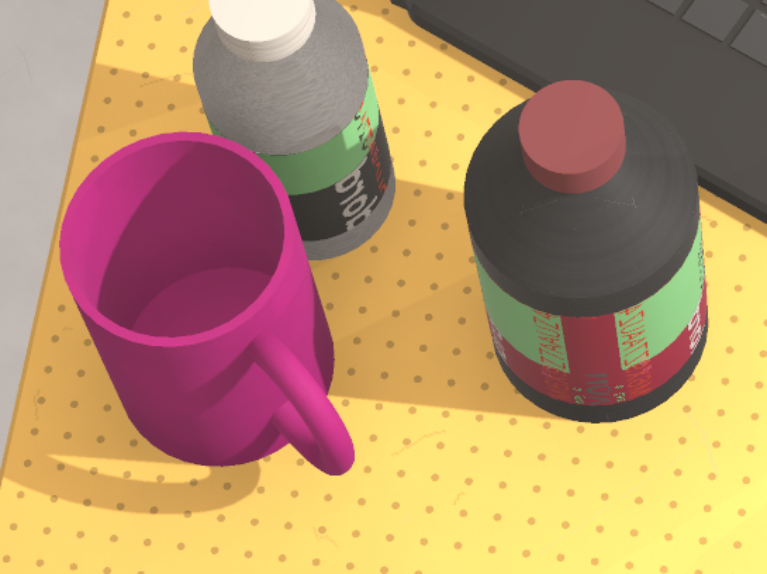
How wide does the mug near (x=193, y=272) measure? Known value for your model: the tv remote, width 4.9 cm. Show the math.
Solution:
Distance from the camera: about 112.8 cm
Endpoints: (99, 351), (314, 284)
Size in the image = sqrt((314 - 99)^2 + (351 - 284)^2) = 225 px
Focal length: about 3750 px
Actual size = distance from the camera * size in the image / focal length = 112.8 * 225 / 3750 = 6.8 cm
